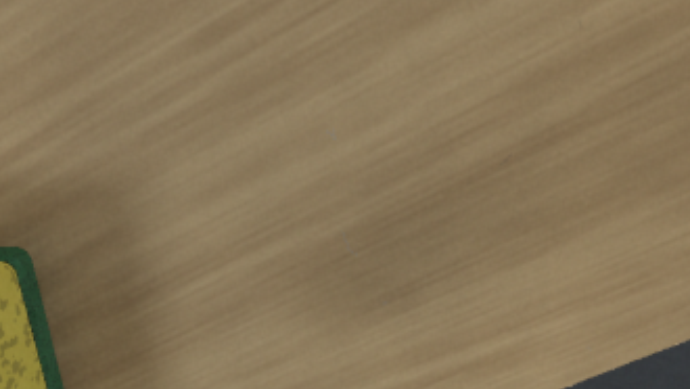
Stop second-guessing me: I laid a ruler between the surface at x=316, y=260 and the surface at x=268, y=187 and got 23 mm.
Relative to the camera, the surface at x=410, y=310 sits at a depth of 166 mm.
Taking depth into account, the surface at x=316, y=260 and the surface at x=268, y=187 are 23 mm apart.
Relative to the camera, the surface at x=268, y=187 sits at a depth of 154 mm.
